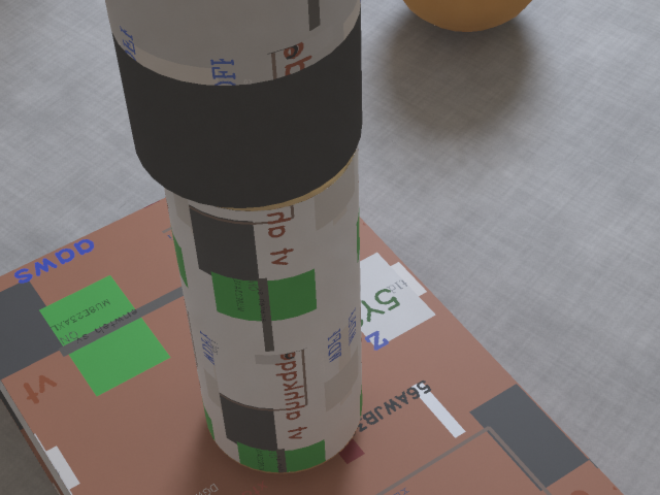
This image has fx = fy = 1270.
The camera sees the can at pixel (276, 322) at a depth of 35 centimetres.
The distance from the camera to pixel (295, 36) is 28 centimetres.
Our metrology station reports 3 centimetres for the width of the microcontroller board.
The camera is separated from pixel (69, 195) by 55 centimetres.
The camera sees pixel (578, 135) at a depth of 57 centimetres.
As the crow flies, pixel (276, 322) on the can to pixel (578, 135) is 26 centimetres.
